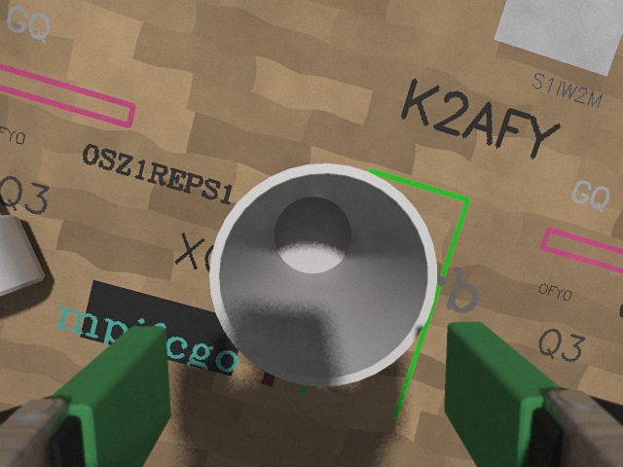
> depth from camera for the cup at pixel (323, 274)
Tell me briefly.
The cup at pixel (323, 274) sits about 234 millimeters away.
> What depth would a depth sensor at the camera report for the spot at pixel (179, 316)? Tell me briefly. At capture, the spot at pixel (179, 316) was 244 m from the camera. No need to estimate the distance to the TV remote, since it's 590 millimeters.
244 m can't be right. It looks like about 244 millimeters.
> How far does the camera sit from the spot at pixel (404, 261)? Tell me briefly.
Approximately 151 millimeters.
